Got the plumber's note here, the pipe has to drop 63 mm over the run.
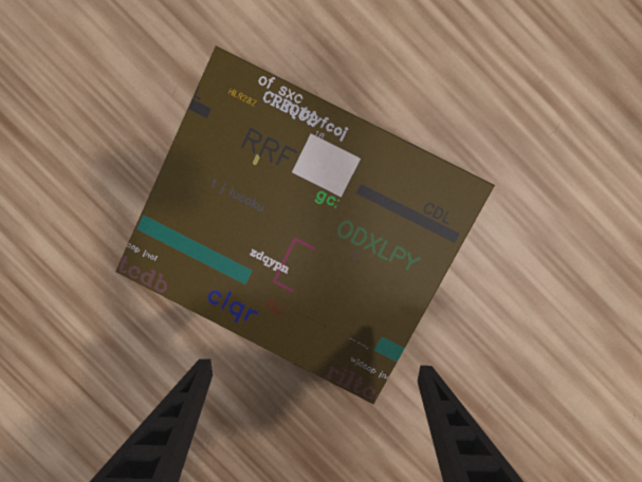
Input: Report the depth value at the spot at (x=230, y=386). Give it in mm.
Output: 219 mm.
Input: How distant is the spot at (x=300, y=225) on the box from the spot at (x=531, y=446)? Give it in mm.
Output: 178 mm.
